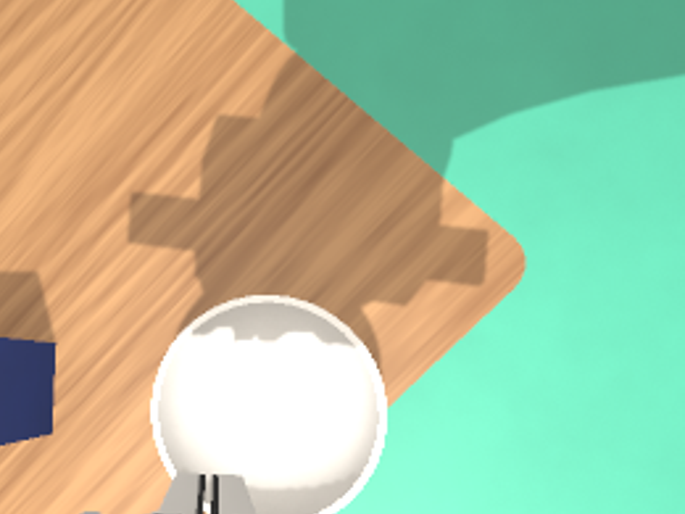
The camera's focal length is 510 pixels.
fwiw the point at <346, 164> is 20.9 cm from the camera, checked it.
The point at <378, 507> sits 18.1 cm from the camera.
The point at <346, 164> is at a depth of 20.9 cm.
